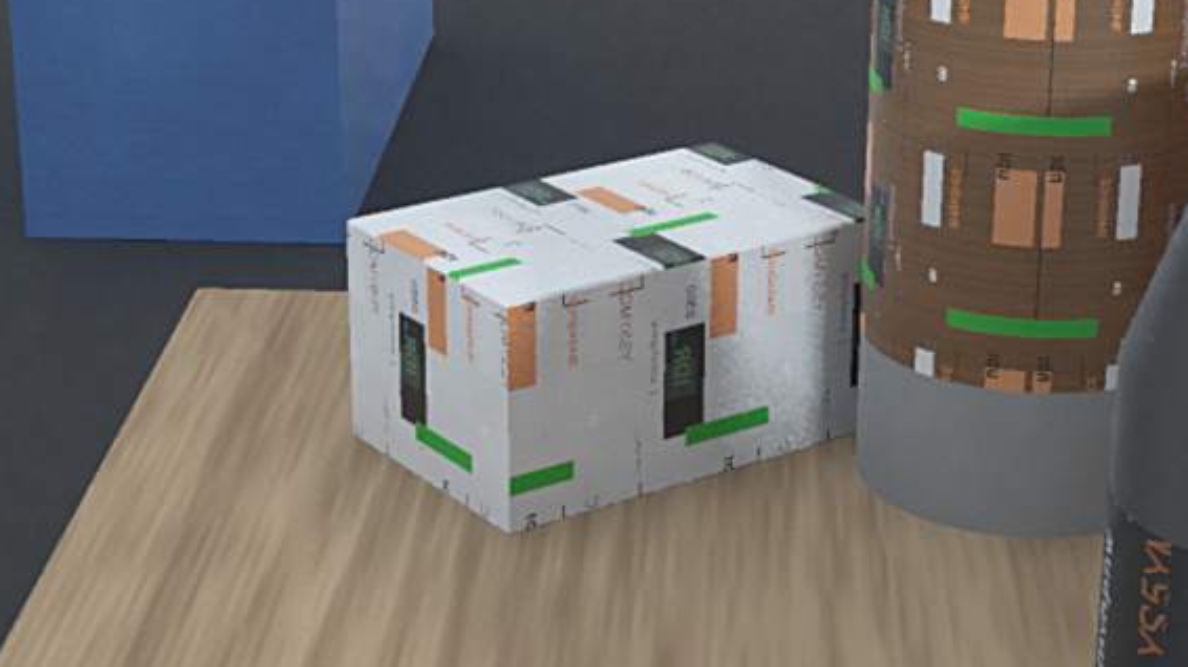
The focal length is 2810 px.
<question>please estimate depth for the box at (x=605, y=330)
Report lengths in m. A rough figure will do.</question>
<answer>0.71 m from the camera.</answer>
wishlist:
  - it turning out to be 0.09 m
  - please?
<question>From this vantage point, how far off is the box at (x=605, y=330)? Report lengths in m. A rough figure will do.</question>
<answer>I'd say 0.71 m.</answer>
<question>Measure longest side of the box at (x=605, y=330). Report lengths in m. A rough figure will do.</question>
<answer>Estimated 0.14 m.</answer>
